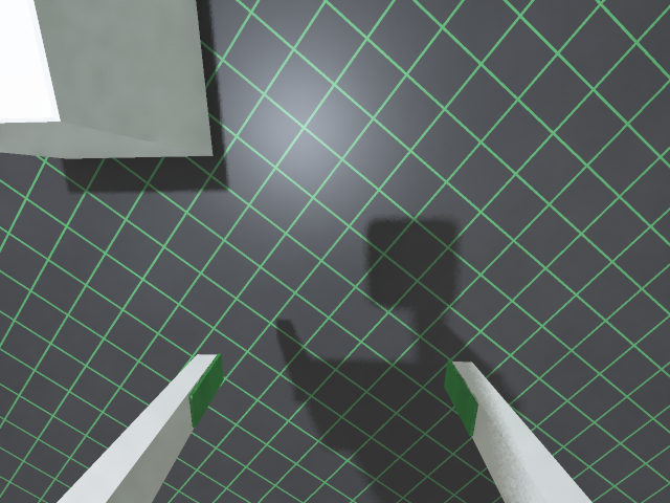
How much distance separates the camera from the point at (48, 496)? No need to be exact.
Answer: Roughly 21 cm from the viewpoint.
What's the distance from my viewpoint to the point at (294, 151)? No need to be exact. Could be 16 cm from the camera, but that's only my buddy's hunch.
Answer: Estimated at 15 cm.
